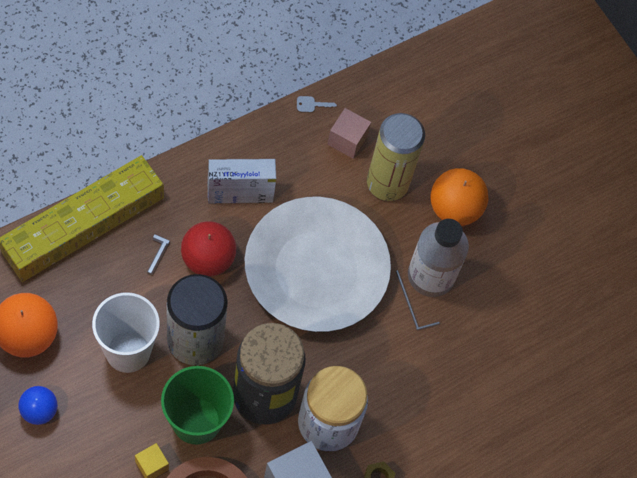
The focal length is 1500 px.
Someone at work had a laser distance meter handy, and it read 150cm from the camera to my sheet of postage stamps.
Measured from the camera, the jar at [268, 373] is 158cm away.
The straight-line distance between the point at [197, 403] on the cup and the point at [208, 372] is 7cm.
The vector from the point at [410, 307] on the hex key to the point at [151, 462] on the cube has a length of 36cm.
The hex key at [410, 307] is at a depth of 178cm.
